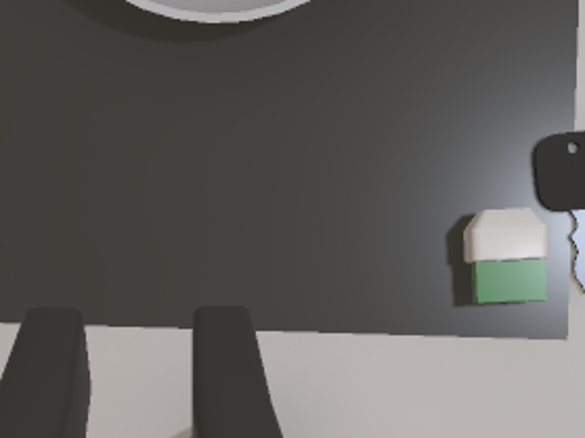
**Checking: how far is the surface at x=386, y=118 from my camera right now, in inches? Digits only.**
15.2

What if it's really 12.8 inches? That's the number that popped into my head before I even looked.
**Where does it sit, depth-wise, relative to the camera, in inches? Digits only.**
15.2

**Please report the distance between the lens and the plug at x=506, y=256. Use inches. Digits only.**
14.3

